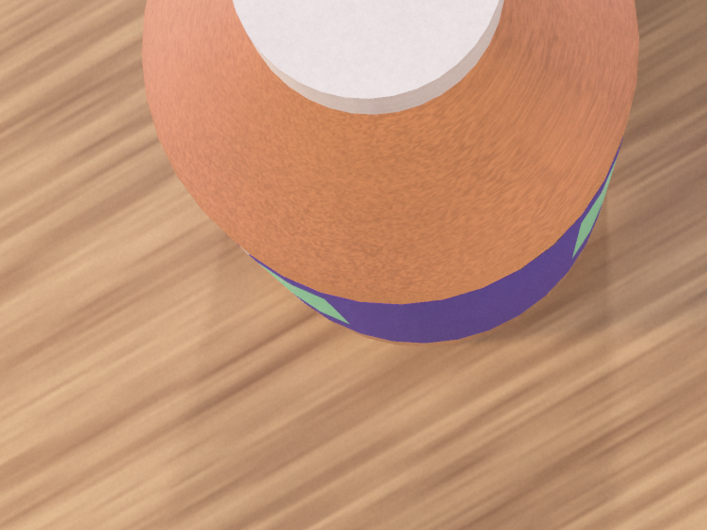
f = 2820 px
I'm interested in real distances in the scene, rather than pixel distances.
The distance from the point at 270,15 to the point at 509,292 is 12 centimetres.
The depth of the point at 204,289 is 50 centimetres.
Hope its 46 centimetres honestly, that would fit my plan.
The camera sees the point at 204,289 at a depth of 50 centimetres.
